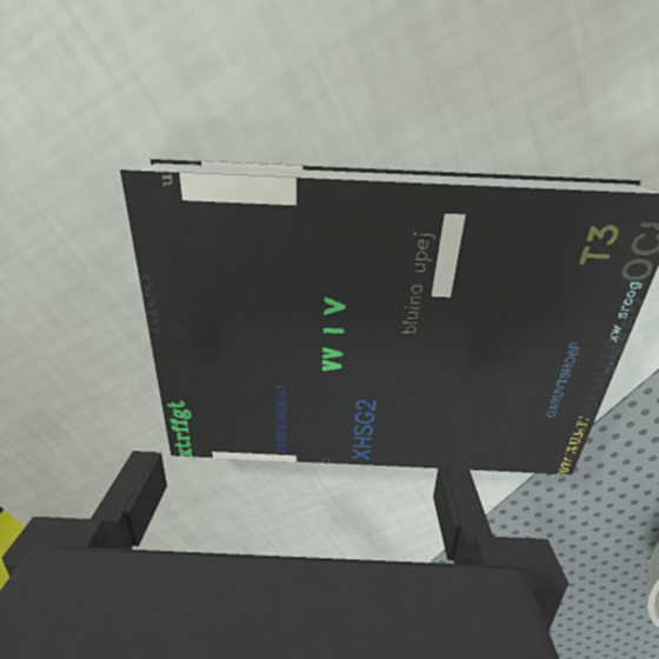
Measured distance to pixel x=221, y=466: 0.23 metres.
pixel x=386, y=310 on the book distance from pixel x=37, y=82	0.14 metres
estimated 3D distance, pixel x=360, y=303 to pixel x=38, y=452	0.191 metres
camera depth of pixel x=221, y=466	0.23 metres
